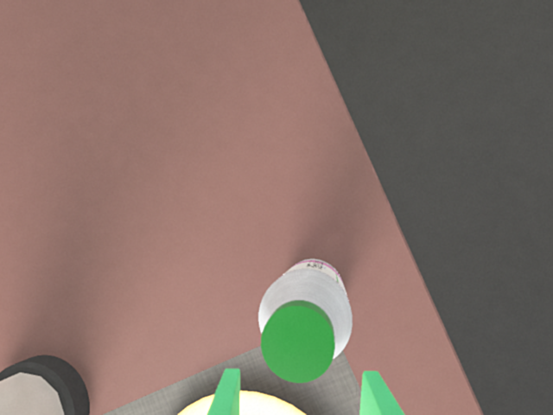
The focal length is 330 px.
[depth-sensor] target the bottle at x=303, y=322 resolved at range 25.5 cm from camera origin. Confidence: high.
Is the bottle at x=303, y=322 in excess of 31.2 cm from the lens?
no
